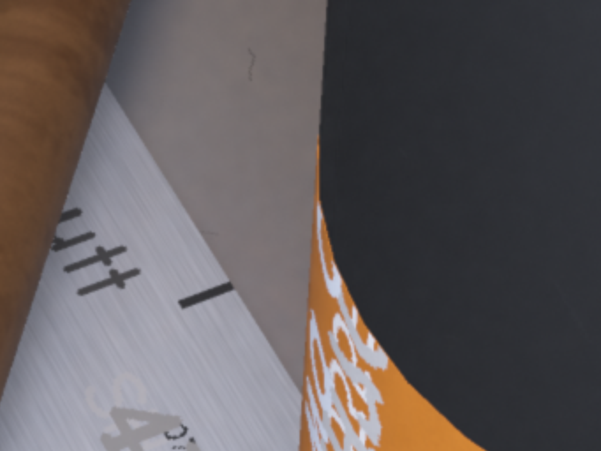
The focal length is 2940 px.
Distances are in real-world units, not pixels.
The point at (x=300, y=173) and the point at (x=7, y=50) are 5.4 cm apart.
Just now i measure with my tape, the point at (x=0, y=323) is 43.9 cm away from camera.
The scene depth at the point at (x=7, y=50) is 46.7 cm.
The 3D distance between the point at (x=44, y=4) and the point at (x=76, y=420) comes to 6.9 cm.
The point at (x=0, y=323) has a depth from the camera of 43.9 cm.
